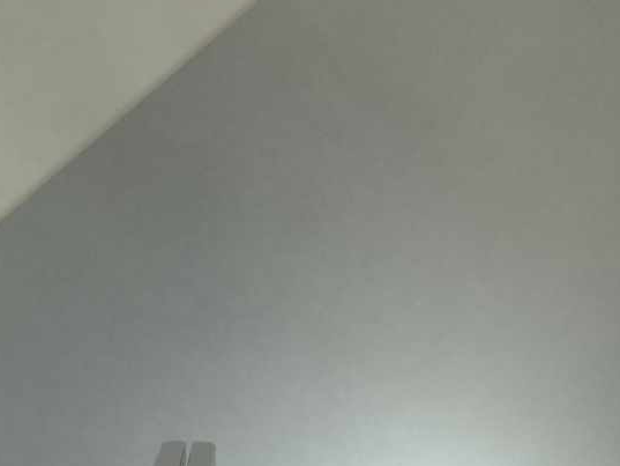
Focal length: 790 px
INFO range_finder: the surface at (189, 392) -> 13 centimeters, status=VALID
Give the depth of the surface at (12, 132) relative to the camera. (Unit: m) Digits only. 0.123
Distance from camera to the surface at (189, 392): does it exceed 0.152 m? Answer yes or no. no
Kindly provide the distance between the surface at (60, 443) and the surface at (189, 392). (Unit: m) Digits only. 0.023
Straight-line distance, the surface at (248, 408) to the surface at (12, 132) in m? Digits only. 0.058
